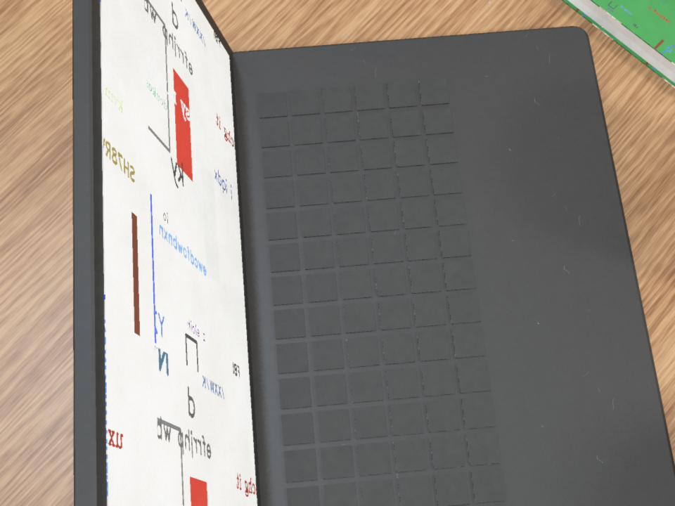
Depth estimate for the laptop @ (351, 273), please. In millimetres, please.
560
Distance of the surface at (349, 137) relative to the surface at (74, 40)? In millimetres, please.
227
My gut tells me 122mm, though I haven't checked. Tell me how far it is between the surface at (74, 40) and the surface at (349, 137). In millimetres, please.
227
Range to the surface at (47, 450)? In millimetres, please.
539
